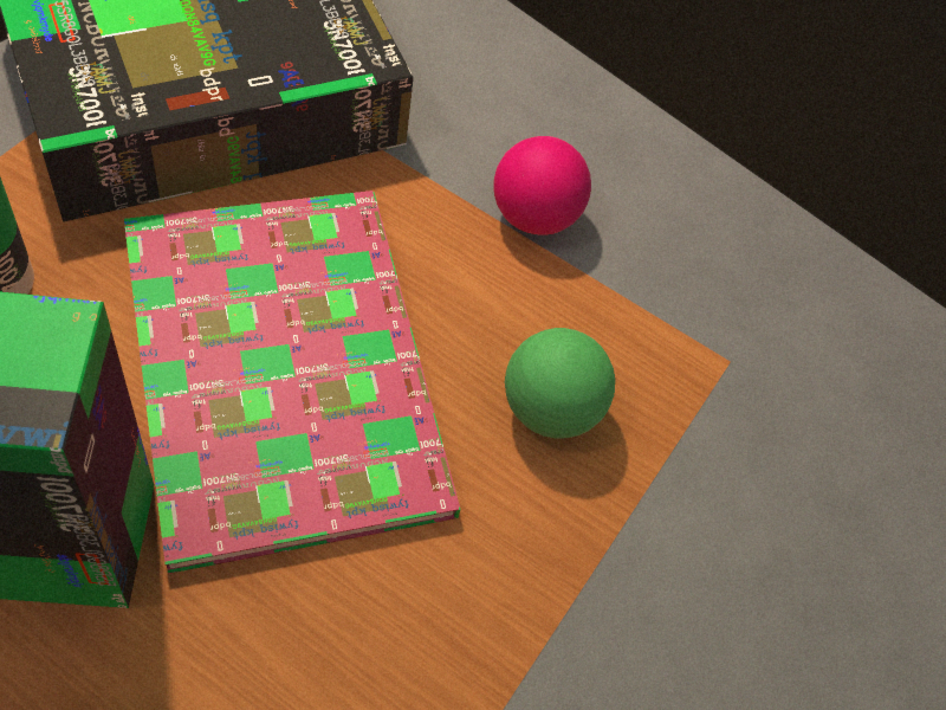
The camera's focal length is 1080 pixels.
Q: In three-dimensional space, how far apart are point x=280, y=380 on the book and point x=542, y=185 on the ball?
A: 18cm
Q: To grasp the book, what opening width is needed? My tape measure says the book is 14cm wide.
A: 14cm
